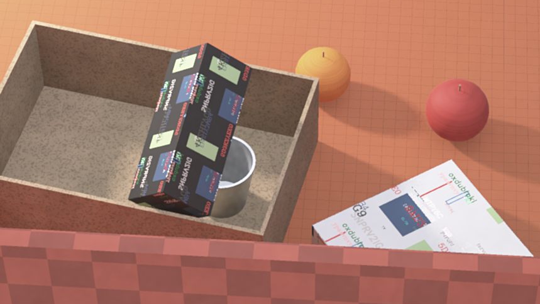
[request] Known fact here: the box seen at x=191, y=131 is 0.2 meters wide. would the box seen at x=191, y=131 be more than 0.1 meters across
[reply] yes
